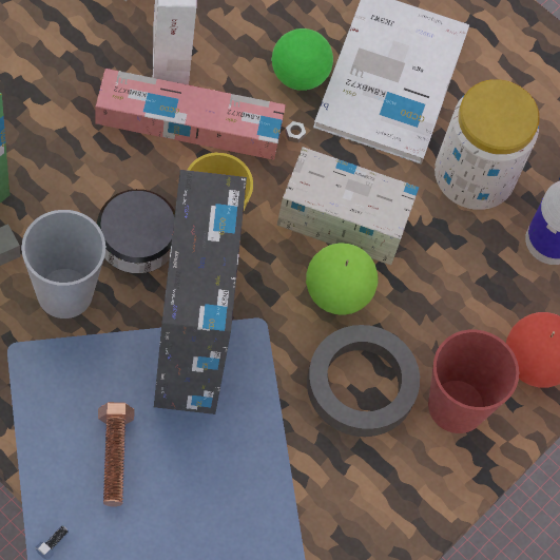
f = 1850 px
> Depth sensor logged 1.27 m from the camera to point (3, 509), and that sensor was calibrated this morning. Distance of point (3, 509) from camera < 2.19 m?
Yes
